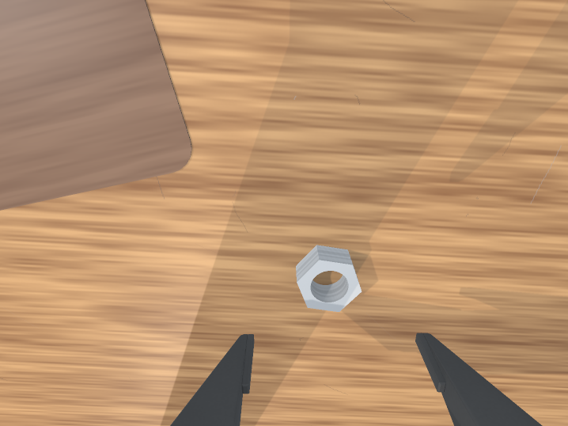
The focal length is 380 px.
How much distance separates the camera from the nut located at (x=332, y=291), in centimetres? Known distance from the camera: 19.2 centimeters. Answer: 19.2 centimeters
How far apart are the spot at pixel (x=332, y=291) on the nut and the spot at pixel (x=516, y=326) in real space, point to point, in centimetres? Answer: roughly 10.7 centimeters
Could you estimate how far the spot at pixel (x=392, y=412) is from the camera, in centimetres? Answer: roughly 23.7 centimeters
